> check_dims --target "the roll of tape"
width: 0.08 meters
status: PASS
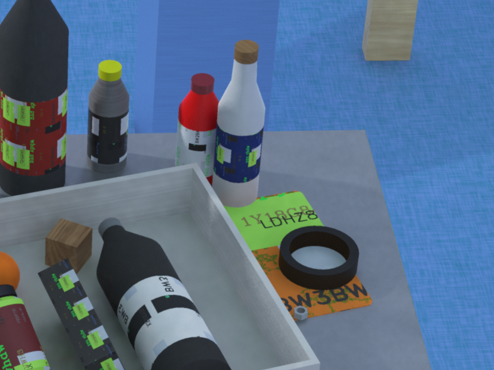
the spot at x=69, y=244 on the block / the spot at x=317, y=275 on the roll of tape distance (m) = 0.25
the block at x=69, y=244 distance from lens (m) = 2.25
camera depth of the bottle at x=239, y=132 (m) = 2.31
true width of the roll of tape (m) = 0.08
